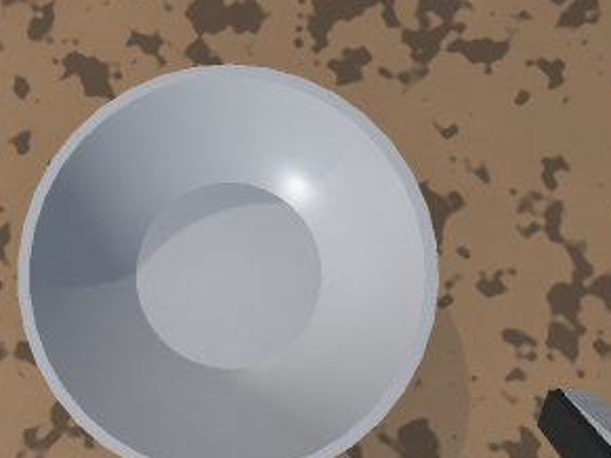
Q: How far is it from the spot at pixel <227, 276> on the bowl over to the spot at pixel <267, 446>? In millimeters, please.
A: ~47mm.
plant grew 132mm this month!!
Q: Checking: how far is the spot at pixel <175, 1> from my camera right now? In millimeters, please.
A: ~174mm.
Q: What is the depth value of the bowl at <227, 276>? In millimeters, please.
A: ~162mm.
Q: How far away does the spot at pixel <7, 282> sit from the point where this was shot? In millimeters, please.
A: ~161mm.
